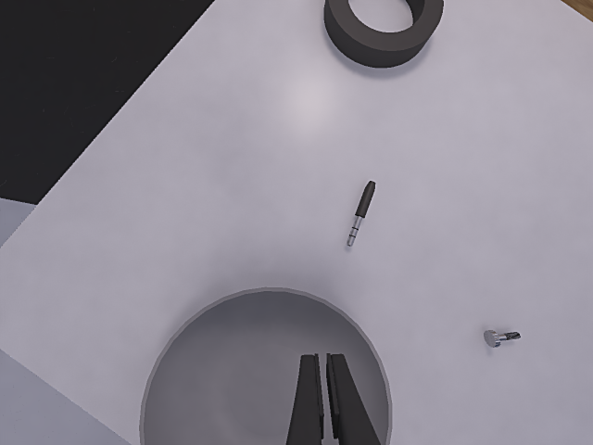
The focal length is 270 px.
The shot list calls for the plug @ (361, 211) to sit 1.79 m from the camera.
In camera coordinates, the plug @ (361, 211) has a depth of 0.25 m.
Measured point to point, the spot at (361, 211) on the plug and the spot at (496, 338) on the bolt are 0.16 m apart.
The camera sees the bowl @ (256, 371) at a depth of 0.23 m.
